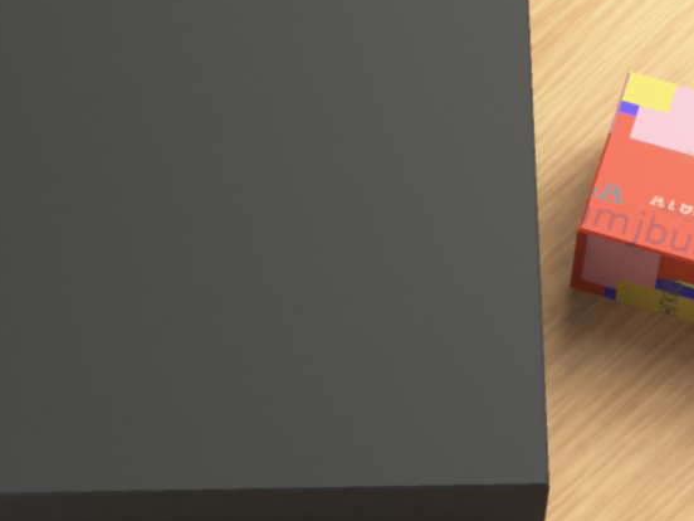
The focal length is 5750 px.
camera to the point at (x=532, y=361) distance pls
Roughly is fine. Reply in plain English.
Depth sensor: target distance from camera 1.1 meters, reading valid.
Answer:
Relative to the camera, the point at (x=532, y=361) sits at a depth of 1.1 meters.
